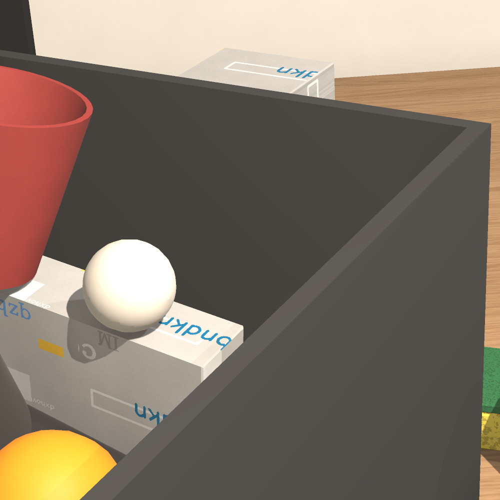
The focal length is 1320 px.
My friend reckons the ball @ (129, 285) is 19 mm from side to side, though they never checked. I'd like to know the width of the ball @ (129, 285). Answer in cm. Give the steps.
Depth ≈ 59.8 cm
Endpoints: (82, 286), (175, 286)
Apparent span = 175 - 82 = 93 px
Physical span = depth × apparent span / focal length = 59.8 × 93 / 1320 = 4.2 cm
